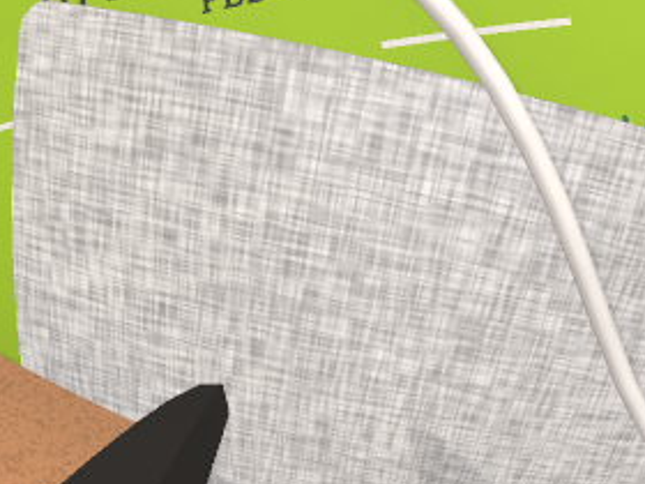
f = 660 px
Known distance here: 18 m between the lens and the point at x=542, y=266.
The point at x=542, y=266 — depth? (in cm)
It looks closer to 18 centimeters, so I'd double-check that 18 m.
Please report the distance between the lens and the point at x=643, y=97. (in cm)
15.9 centimeters
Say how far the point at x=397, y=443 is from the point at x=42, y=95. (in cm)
15.6 centimeters
